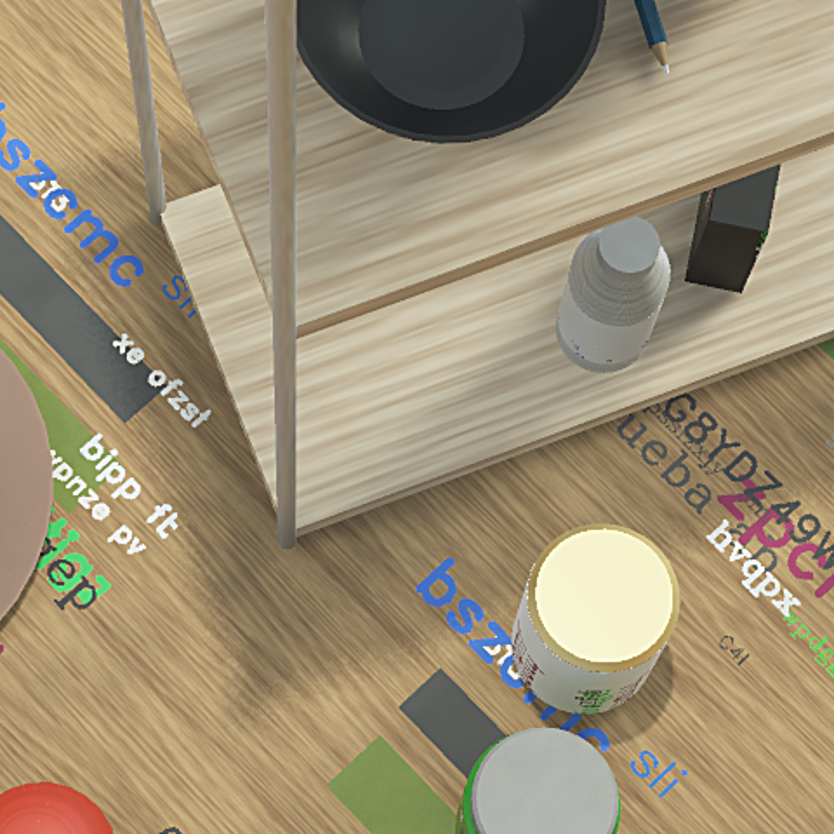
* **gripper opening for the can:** 0.07 meters
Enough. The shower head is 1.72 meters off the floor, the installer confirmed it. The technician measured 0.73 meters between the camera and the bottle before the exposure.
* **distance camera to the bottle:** 0.73 meters
